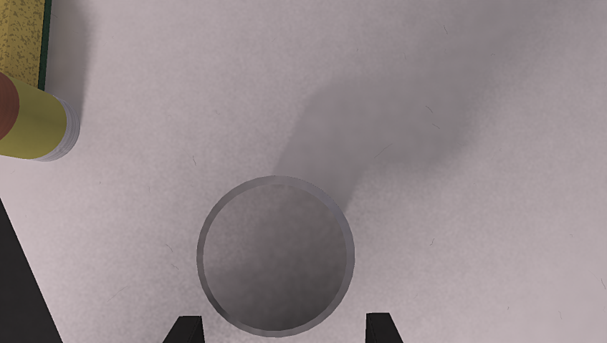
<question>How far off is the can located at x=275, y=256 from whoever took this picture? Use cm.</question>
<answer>13 cm.</answer>
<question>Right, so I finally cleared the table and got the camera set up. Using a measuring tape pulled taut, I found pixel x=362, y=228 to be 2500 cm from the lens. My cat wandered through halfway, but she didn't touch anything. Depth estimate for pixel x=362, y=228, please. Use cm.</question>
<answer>Roughly 25.2 cm. The 2500 cm figure must have the wrong number or unit.</answer>
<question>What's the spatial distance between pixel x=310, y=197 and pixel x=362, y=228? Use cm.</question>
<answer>13.1 cm.</answer>
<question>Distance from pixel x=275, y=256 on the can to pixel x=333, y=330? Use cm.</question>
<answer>14.6 cm.</answer>
